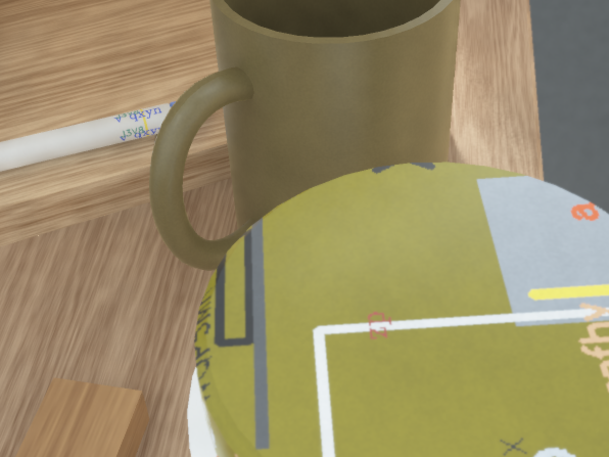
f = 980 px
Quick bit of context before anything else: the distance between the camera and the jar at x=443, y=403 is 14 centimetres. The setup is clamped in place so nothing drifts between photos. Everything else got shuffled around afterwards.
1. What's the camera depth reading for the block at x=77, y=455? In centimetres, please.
28.7 centimetres
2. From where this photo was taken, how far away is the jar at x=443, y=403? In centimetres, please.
14 centimetres
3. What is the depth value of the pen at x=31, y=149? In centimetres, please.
37.5 centimetres
